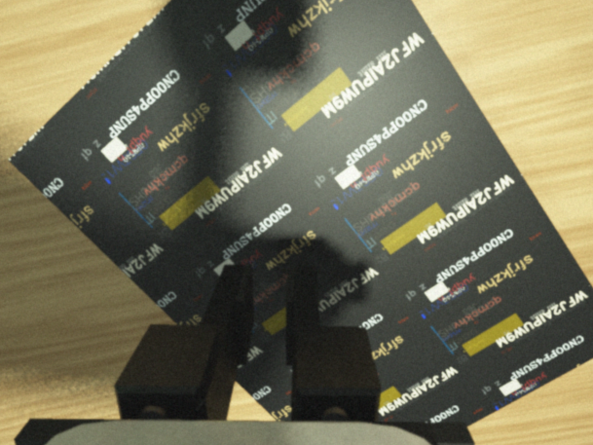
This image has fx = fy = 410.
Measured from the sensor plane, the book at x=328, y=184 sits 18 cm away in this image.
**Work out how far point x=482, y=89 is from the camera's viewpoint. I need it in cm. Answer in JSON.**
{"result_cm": 20}

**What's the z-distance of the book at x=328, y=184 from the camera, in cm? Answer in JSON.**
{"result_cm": 18}

